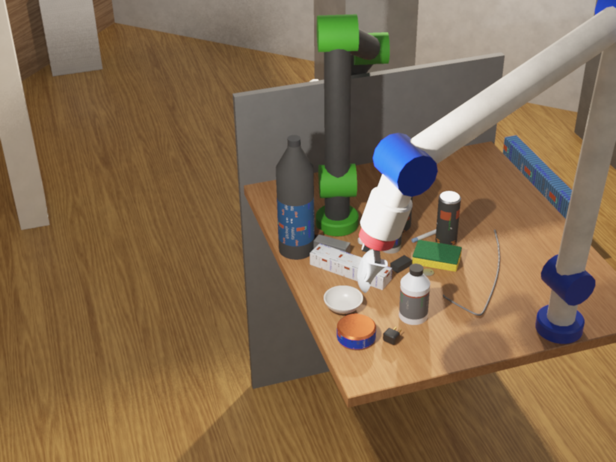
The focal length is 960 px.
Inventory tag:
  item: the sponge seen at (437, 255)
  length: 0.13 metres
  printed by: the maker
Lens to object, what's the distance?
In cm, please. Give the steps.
Actual span: about 13.0 cm (given)
Edges: (413, 251), (459, 259)
Apparent span = sqrt((459 - 413)^2 + (259 - 251)^2) = 47 px
Depth = focal length * actual span / apparent span = 960 * 13.0 / 47 = 265.5 cm
